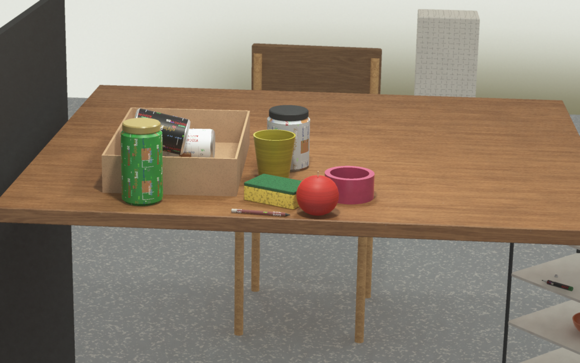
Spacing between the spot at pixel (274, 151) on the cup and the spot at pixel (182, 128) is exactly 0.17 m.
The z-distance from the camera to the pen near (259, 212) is 2.21 m.
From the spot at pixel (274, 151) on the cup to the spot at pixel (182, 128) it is 0.17 m.
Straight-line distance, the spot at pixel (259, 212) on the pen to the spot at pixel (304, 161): 0.26 m.
